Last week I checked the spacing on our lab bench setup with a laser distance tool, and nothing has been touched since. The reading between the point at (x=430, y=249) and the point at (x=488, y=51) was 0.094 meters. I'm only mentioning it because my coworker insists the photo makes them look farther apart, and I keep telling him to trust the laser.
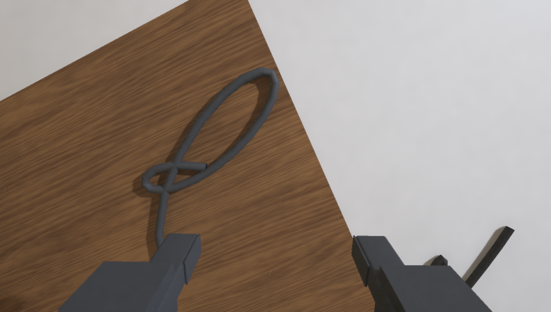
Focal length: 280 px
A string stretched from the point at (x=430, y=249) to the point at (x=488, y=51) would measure 0.094 meters.
